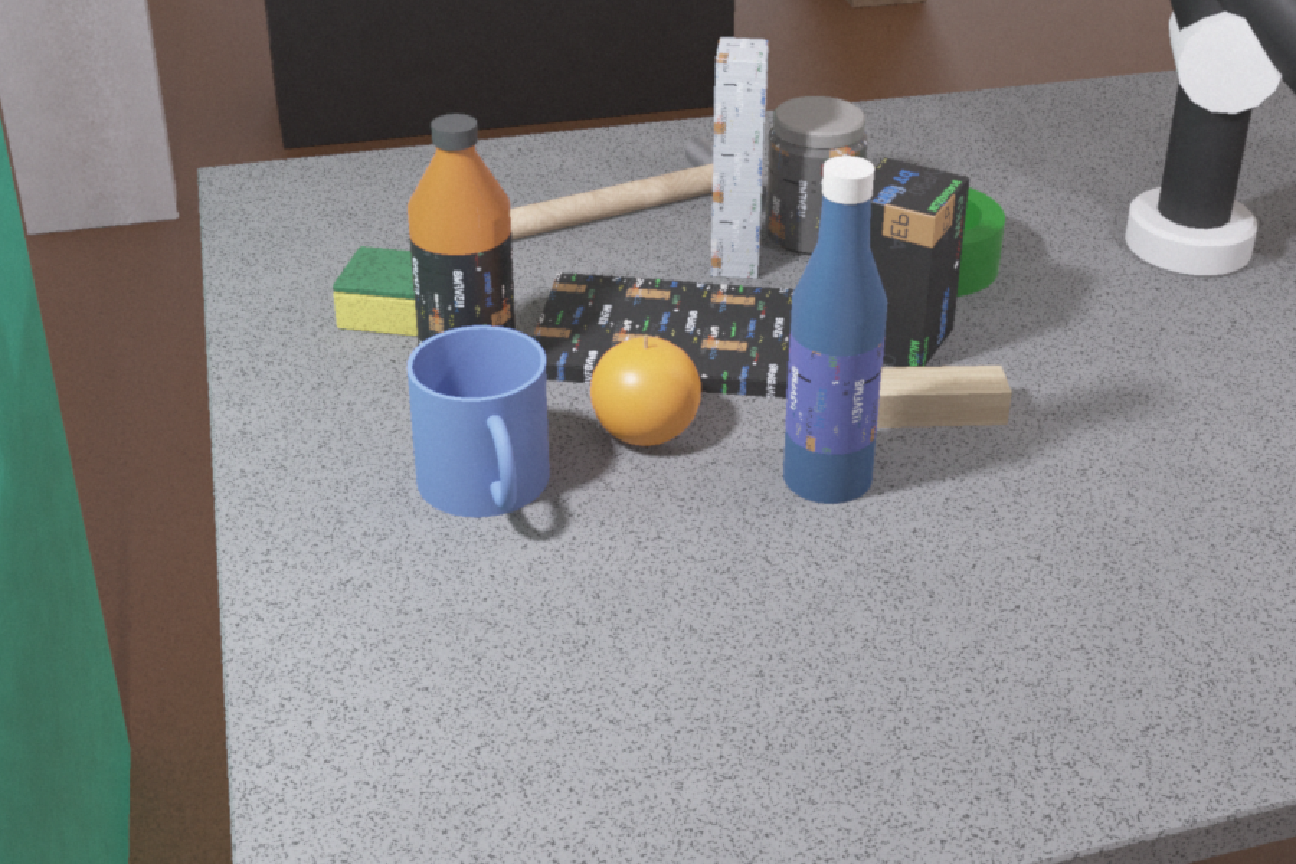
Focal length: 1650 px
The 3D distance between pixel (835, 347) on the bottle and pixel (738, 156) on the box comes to 29.8cm.
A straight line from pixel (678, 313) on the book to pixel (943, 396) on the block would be 22.4cm long.
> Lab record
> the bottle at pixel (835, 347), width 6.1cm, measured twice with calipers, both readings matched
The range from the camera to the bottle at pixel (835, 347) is 105.5cm.
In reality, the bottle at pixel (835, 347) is 6.1cm wide.
